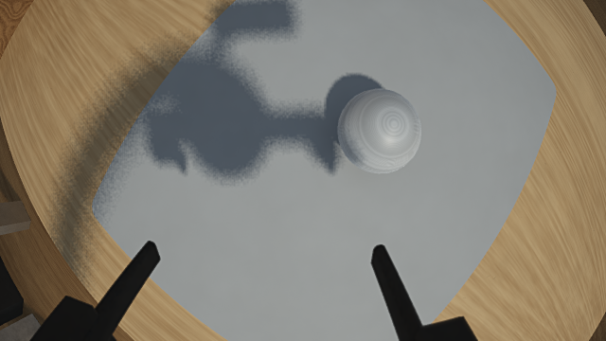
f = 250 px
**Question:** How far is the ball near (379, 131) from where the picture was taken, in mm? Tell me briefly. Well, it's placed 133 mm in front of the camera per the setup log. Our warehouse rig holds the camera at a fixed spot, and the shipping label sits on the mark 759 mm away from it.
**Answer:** The range from the camera to the ball near (379, 131) is 133 mm.

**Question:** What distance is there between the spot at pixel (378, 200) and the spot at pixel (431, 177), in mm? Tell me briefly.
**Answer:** The spot at pixel (378, 200) and the spot at pixel (431, 177) are 49 mm apart.

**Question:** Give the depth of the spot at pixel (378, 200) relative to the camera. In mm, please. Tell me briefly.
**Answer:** The spot at pixel (378, 200) sits 187 mm from the camera.

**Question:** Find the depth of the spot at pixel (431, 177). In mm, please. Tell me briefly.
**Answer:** The spot at pixel (431, 177) is at a depth of 187 mm.

